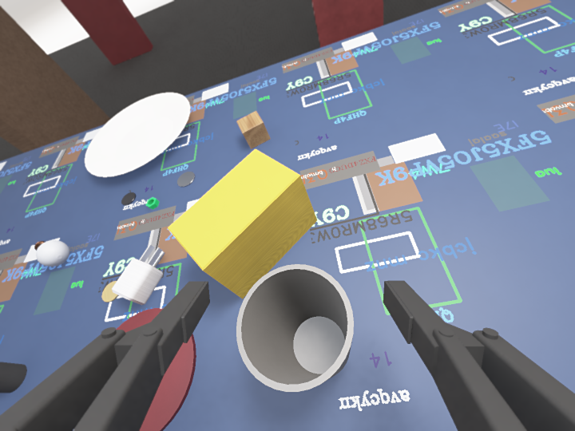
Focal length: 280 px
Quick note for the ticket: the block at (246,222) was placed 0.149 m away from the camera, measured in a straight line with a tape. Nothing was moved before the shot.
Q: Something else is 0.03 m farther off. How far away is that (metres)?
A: 0.179
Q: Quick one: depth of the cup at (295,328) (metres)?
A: 0.156
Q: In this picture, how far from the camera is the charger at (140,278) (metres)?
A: 0.192
